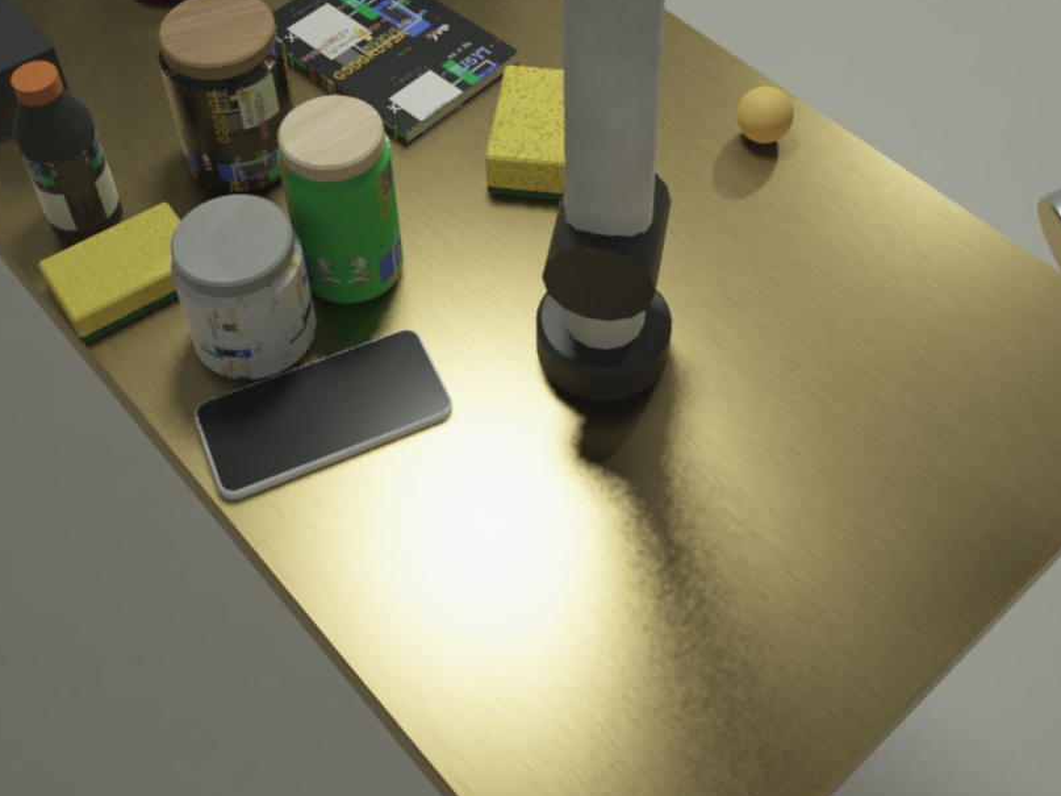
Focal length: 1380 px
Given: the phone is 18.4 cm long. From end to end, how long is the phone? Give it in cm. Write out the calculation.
Real size ≈ 18.4 cm (given)
No estimate is needed, so the answer is 18.4 cm.
